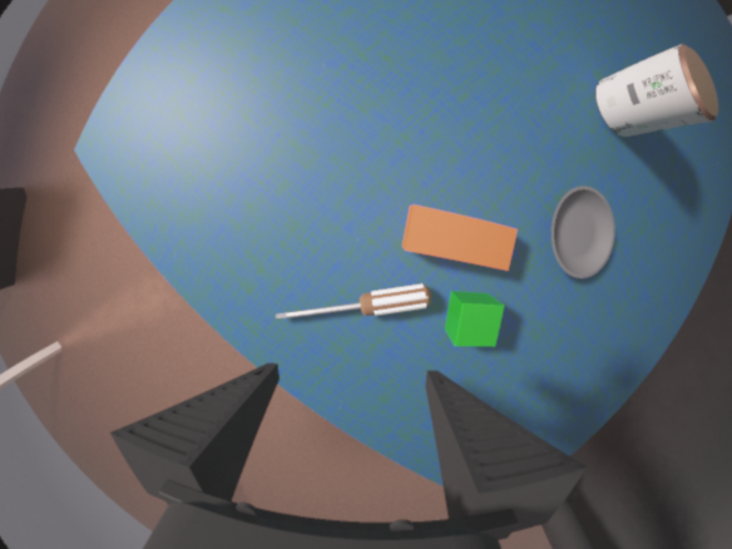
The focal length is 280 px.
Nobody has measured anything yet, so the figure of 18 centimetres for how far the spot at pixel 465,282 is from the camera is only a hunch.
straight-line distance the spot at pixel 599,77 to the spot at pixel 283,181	34 centimetres.
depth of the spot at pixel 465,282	23 centimetres.
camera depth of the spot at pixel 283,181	21 centimetres.
